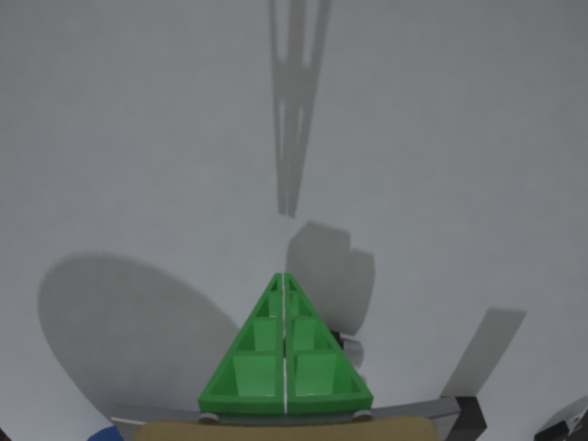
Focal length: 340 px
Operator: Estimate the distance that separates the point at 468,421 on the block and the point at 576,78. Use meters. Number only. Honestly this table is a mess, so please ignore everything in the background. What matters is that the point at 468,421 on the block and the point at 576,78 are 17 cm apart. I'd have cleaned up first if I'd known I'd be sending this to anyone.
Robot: 0.17
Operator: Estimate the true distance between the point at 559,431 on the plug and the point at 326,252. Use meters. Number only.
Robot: 0.245
